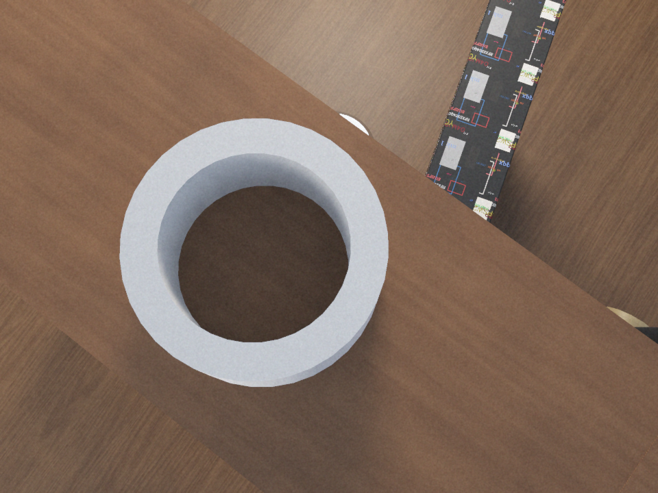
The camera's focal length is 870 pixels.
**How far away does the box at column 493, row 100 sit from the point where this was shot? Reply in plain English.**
The depth is 628 mm.

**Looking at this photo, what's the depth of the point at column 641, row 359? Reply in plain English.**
Its depth is about 381 mm.

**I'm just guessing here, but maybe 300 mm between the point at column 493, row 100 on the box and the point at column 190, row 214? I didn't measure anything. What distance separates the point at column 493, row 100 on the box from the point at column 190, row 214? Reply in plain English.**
317 mm

